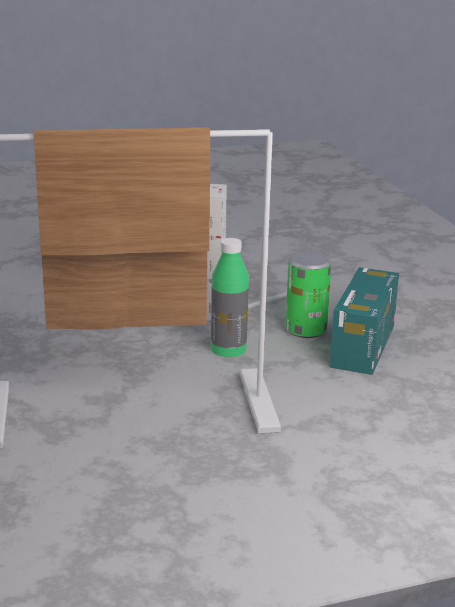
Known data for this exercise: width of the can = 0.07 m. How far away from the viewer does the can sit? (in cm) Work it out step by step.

Actual size = 7.0 cm (given)
Endpoints: (286, 293), (328, 296)
Size in pixels = sqrt((328 - 286)^2 + (296 - 293)^2) = 42 px
Focal length ≈ 1020 px
Distance = focal length * actual size / size in pixels = 1020 * 7.0 / 42 = 170.0 cm
